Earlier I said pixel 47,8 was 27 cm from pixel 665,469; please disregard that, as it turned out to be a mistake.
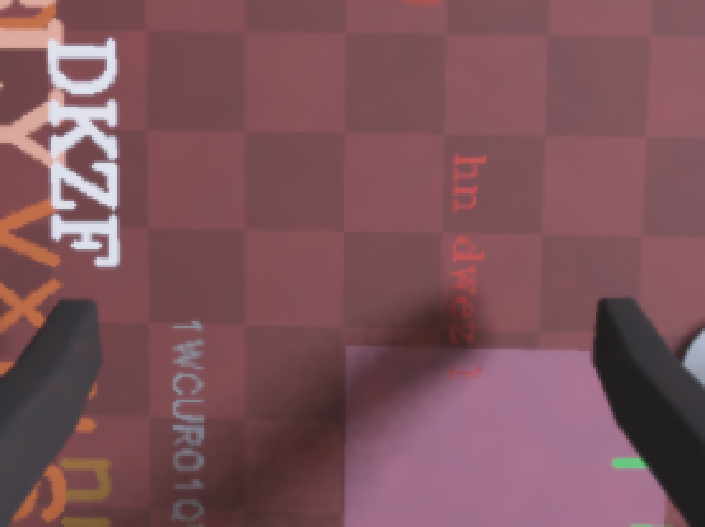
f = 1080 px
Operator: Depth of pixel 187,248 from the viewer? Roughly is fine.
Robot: The camera is 19 cm from pixel 187,248.
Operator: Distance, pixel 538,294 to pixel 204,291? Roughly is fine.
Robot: Roughly 6 cm.
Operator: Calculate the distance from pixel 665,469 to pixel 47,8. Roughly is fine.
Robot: Straight line: 12 cm.
